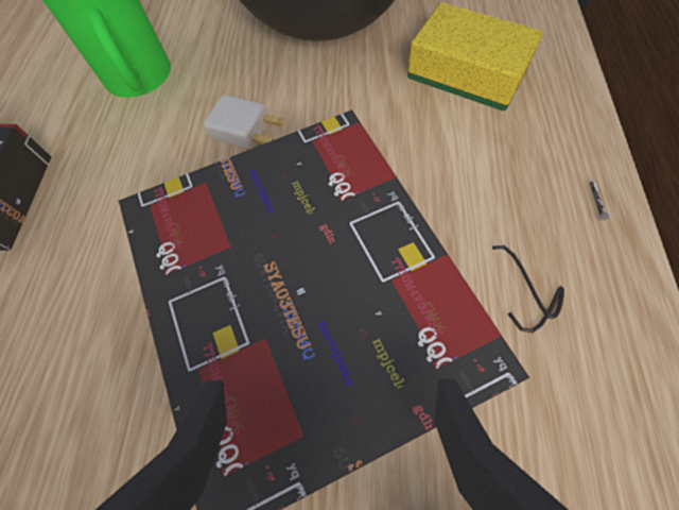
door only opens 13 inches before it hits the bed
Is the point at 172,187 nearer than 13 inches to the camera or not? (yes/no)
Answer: yes
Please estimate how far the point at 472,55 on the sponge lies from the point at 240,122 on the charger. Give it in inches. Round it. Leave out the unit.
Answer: 8
